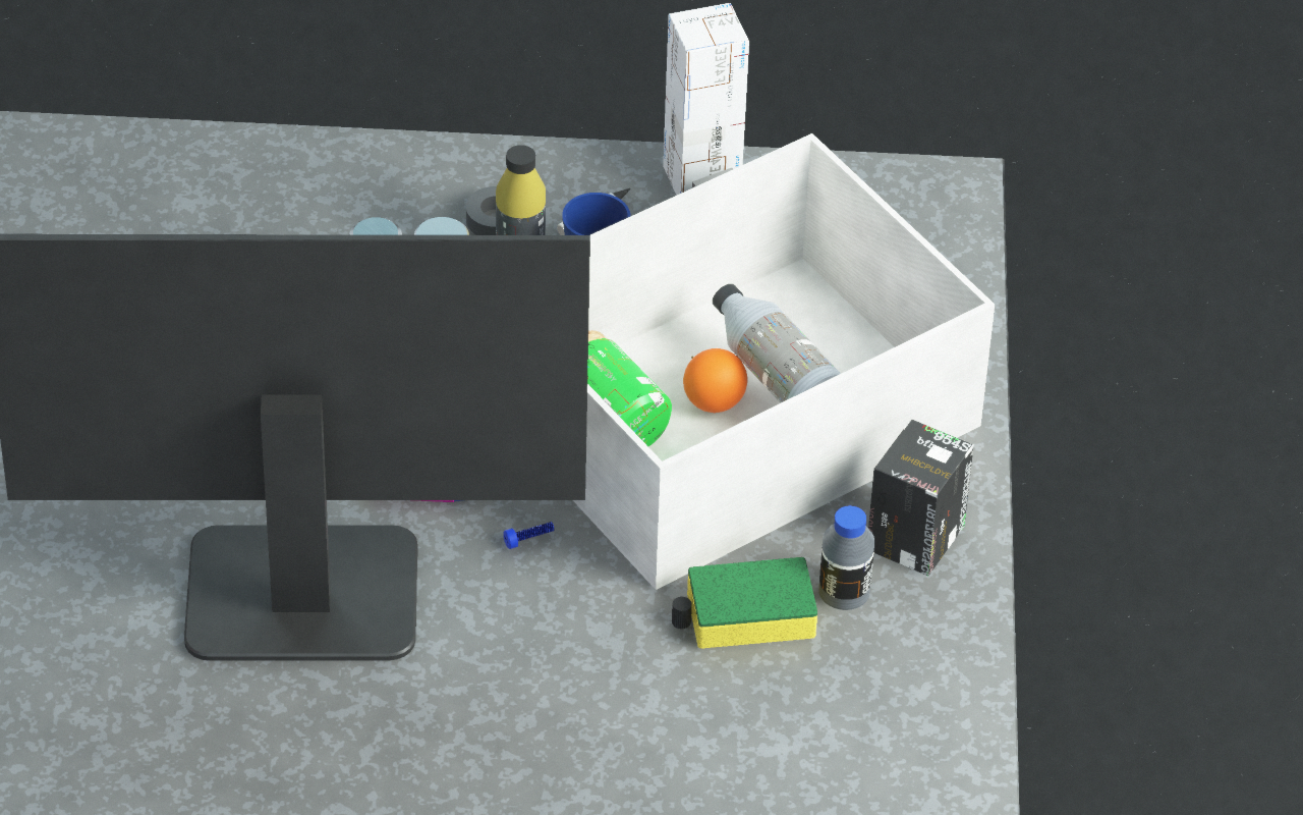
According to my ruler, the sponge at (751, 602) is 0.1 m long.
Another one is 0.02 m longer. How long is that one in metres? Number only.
0.12

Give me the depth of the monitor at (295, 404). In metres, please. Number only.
3.28

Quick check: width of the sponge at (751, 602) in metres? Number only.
0.07

